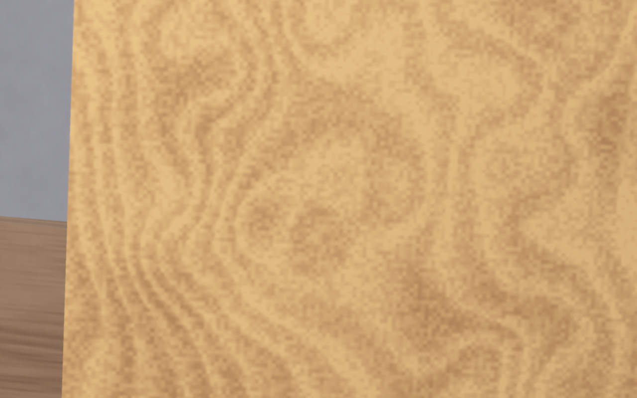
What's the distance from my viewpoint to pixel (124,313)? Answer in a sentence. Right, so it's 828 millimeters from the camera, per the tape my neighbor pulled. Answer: That's given as 828 millimeters.
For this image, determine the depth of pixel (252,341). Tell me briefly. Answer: 832 millimeters from the camera.
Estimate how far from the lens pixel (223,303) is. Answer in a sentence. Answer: That's 830 millimeters.
